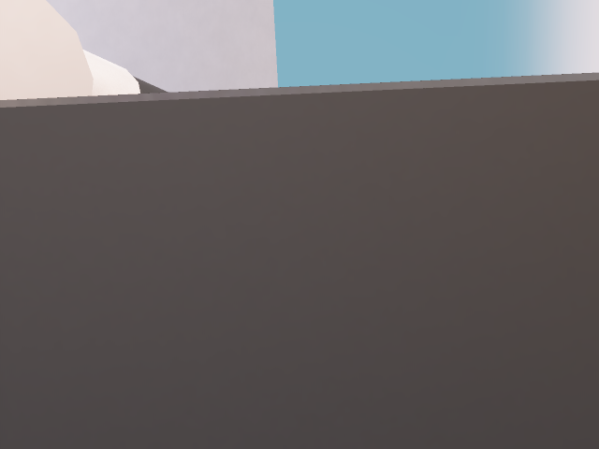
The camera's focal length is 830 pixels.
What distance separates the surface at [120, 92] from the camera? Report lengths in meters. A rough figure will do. 0.38
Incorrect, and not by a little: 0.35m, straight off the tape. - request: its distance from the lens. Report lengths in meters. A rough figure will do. 0.35
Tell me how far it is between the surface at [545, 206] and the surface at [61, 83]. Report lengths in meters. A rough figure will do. 0.18
